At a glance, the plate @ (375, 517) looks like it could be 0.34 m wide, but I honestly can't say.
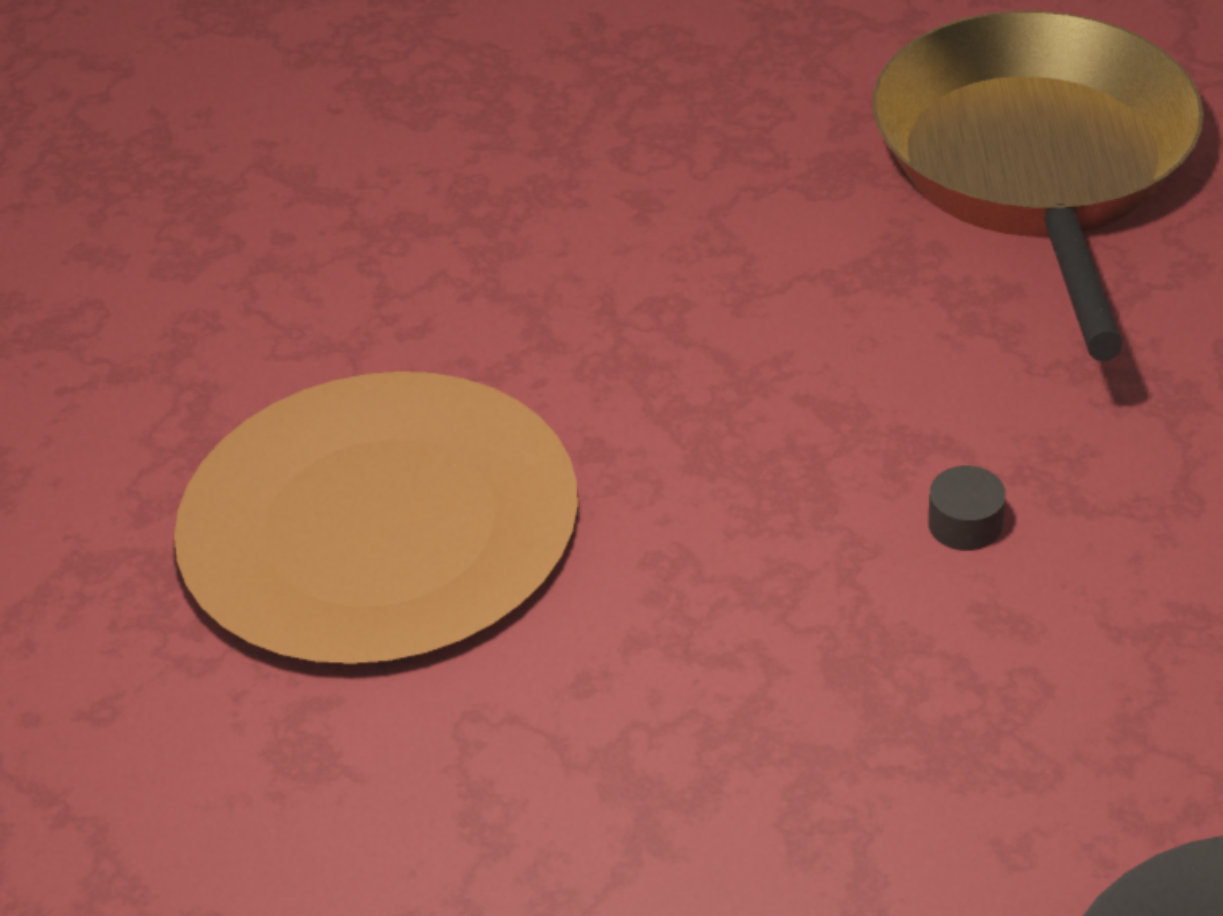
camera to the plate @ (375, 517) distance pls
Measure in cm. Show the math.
Physical size ≈ 24.7 cm
Edges: (178, 559), (573, 474)
Size in the image = sqrt((573 - 178)^2 + (559 - 474)^2) = 404 px
Focal length ≈ 2080 px
Distance from the camera = focal length * physical size / size in the image = 2080 * 24.7 / 404 = 127.2 cm
